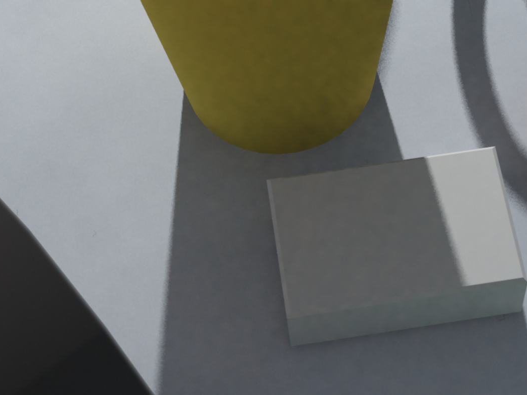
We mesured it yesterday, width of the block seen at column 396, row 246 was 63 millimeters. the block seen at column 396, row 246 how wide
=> 63 millimeters
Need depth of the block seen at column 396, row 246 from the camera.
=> 363 millimeters
